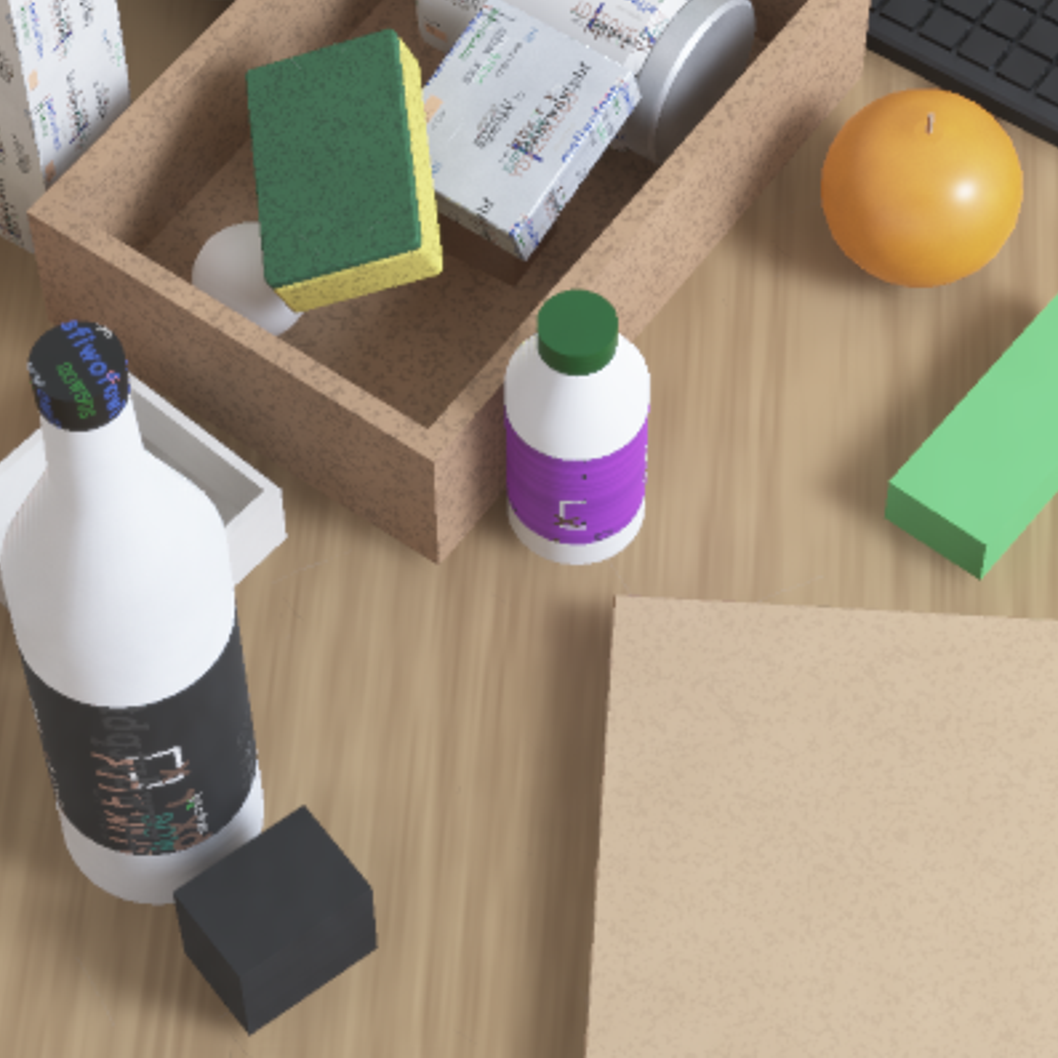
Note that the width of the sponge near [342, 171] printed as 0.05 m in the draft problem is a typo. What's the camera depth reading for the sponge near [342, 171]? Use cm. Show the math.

Actual size ≈ 6.9 cm
Edges: (255, 181), (427, 160)
Size in pixels = √((427 − 255)² + (181 − 160)²) = 173 px
Focal length ≈ 3710 px
Distance = focal length × actual size ÷ size in pixels = 3710 × 6.9 ÷ 173 = 148.0 cm
